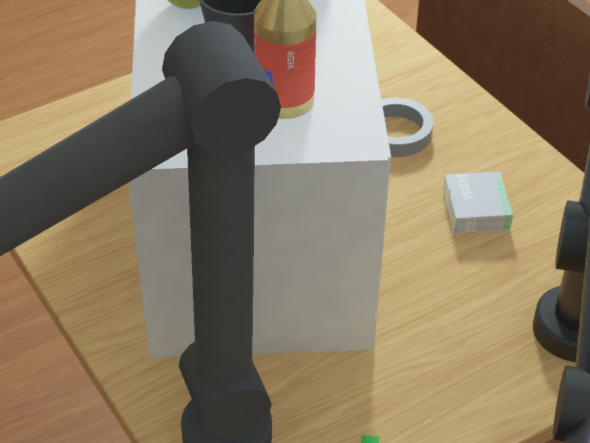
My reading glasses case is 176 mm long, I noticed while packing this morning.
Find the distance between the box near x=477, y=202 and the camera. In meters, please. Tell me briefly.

Its depth is about 1.61 m.

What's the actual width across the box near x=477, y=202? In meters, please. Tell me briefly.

About 0.08 m across.

